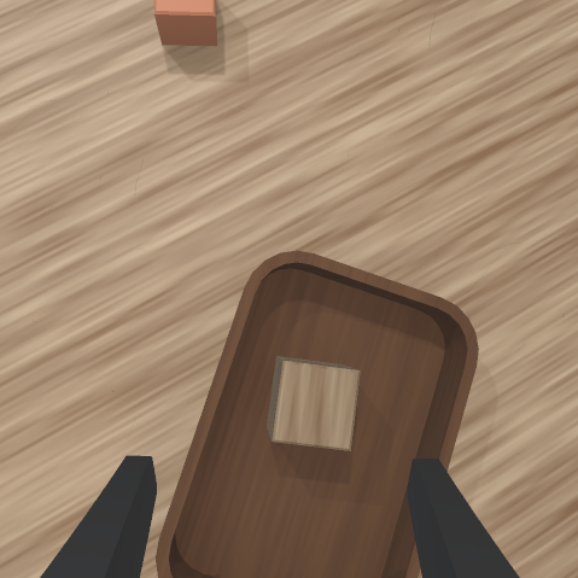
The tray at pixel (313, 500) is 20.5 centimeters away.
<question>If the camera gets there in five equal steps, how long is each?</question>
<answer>4.1 centimeters</answer>
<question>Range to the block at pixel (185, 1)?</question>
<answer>19.2 centimeters</answer>
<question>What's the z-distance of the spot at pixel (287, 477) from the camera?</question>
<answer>20.4 centimeters</answer>
